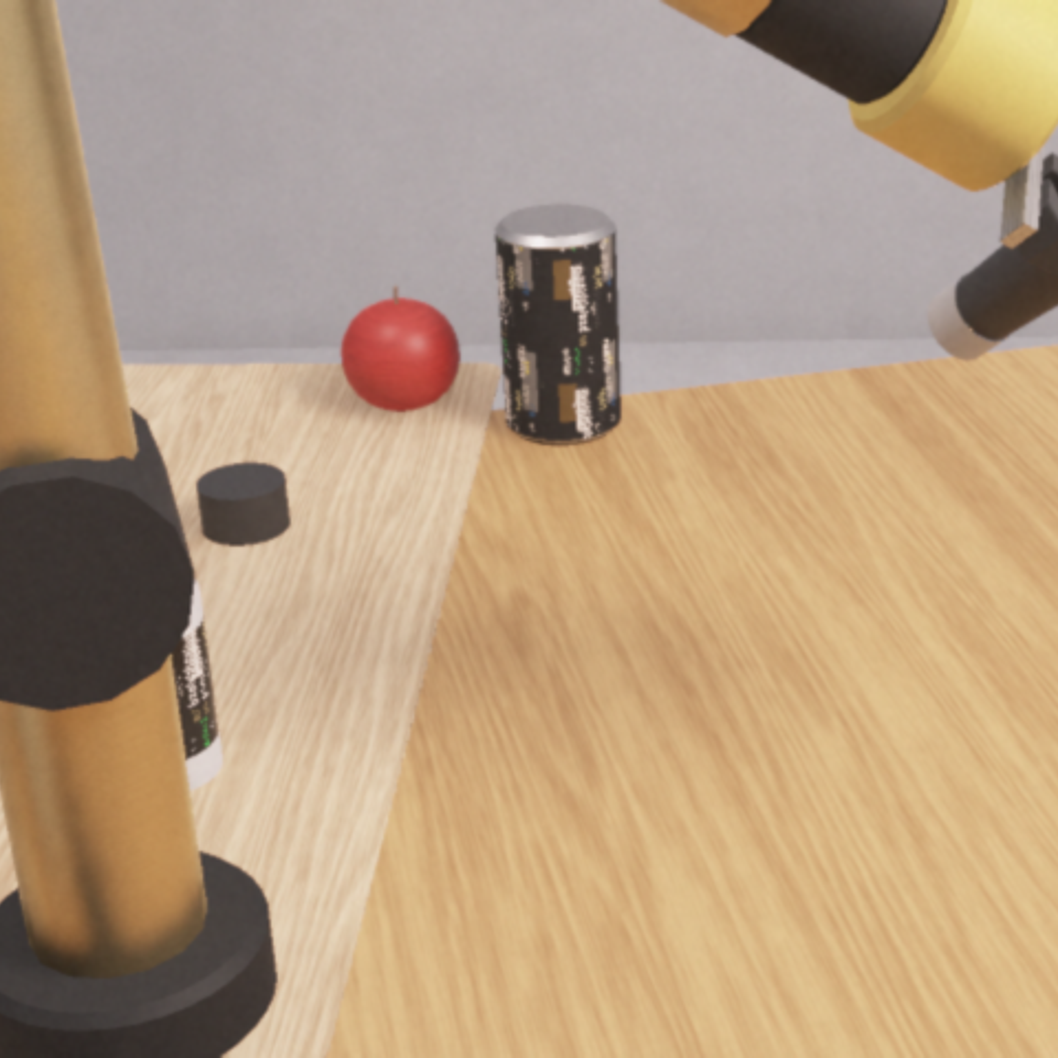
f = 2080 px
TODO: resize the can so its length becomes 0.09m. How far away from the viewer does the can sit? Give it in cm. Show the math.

Actual span ≈ 13.1 cm
Opposite edges: (554, 205), (561, 443)
Span in pixels = √((561 - 554)² + (443 - 205)²) = 238 px
Depth = focal length × actual span / span in pixels = 2080 × 13.1 / 238 = 114.5 cm
